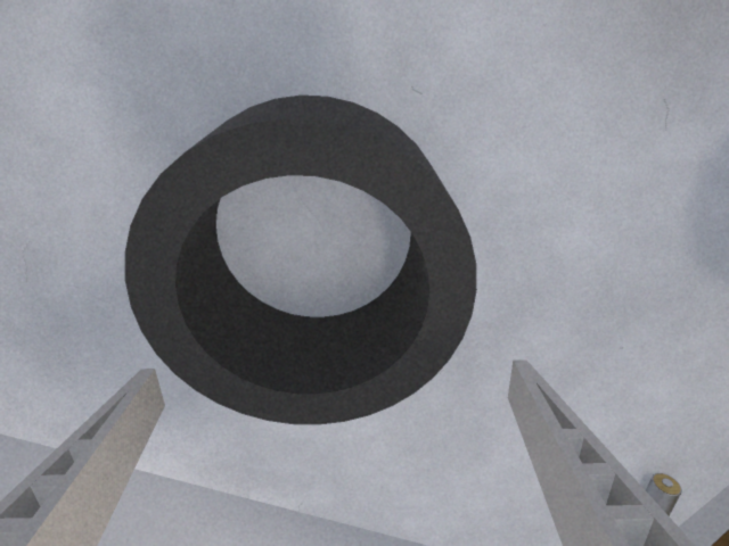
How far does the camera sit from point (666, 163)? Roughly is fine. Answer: Around 0.17 m.
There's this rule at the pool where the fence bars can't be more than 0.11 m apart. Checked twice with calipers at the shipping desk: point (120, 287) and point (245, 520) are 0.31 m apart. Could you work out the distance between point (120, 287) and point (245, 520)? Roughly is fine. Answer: Using the given value, 0.31 m.
